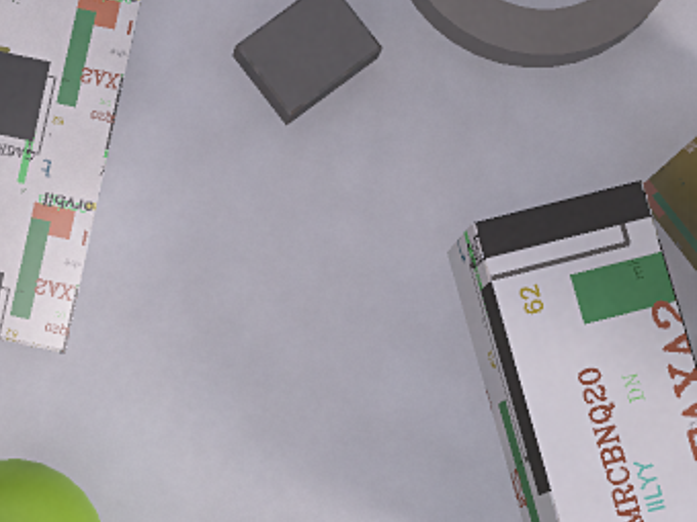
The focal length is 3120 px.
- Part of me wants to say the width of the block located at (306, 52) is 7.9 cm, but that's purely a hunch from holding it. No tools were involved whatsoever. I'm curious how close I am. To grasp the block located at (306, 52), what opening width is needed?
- Roughly 4.5 cm
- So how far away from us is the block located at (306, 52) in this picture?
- Roughly 115.6 cm
